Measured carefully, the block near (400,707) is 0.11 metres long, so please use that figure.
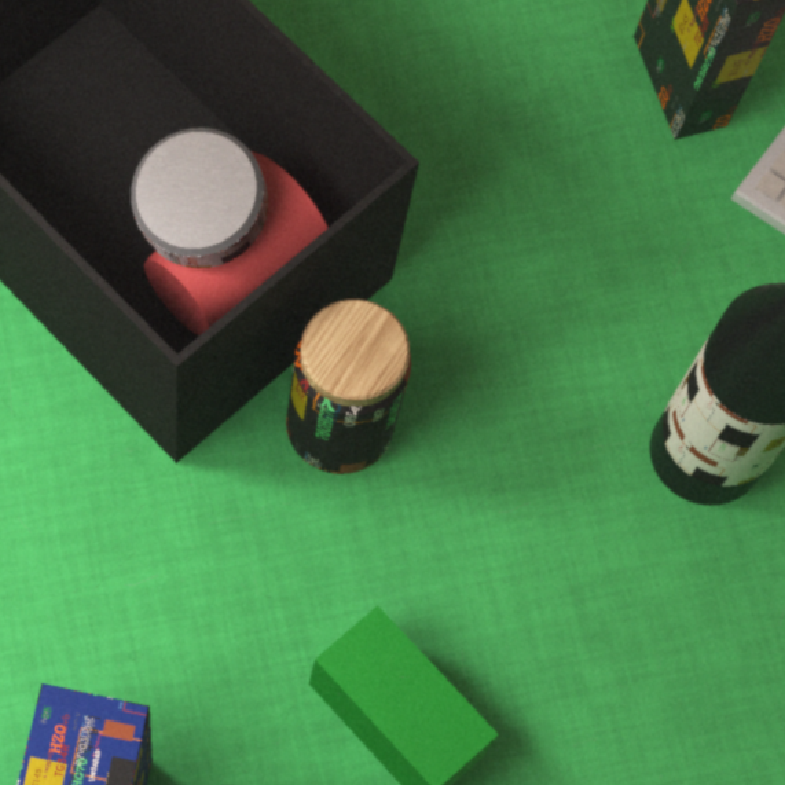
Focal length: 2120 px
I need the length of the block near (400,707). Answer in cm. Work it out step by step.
Actual span = 11.0 cm, as given
So the length is 11.0 cm.
